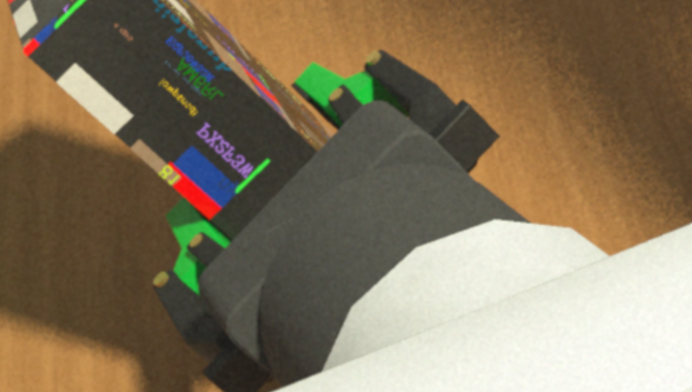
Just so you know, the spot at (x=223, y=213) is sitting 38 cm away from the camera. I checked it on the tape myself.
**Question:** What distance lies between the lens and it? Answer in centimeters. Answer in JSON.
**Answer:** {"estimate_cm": 38}

